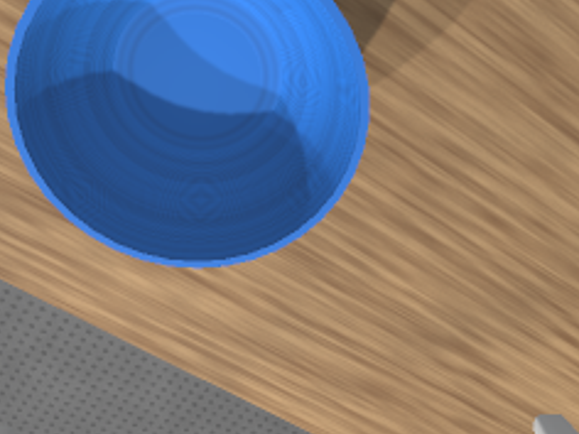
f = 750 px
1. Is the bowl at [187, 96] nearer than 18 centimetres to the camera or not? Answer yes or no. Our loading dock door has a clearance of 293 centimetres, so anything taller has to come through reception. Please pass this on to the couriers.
No.
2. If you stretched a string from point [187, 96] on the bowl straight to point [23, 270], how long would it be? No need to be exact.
12 centimetres.
